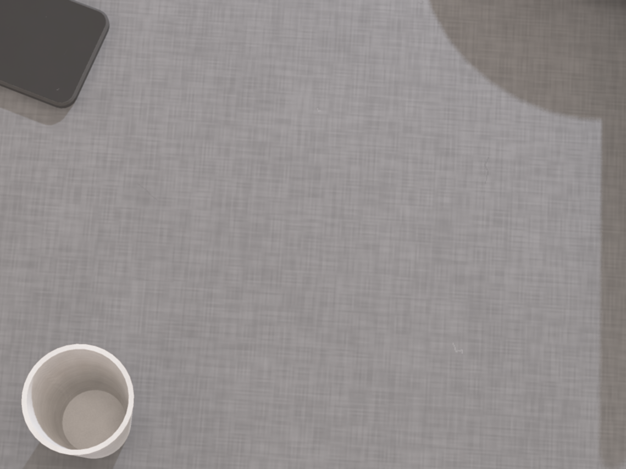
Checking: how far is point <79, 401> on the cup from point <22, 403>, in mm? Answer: Around 89 millimetres
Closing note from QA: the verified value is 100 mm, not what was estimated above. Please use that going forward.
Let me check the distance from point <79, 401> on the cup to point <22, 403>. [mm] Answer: 100 millimetres
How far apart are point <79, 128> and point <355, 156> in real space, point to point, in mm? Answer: Around 214 millimetres
